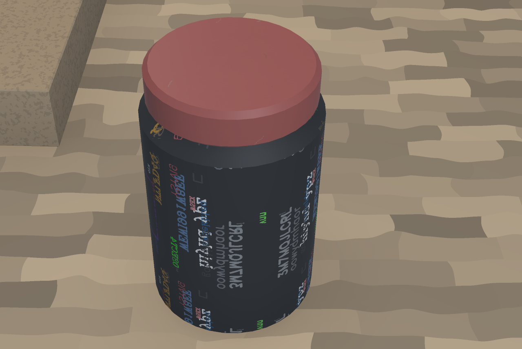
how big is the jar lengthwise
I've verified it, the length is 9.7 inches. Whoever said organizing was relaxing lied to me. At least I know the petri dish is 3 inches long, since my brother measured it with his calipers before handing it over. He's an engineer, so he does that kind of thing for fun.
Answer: It's 9.7 inches long.
